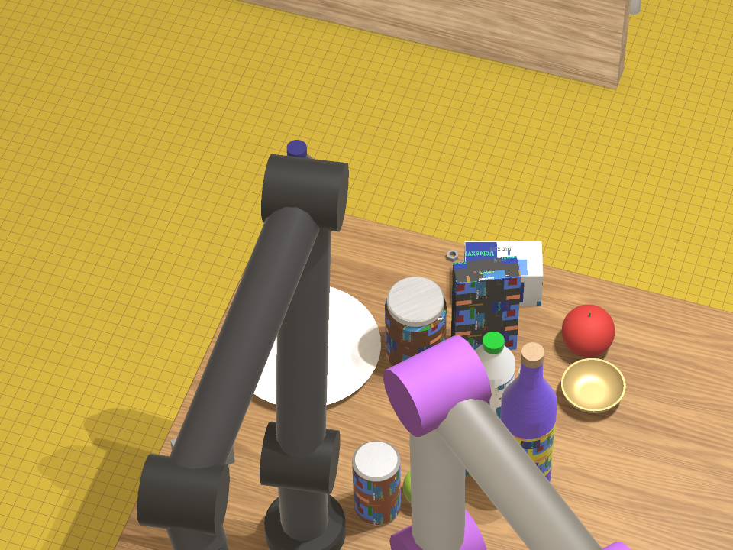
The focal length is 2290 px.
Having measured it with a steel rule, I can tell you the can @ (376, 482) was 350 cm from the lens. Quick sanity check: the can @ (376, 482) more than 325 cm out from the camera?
yep
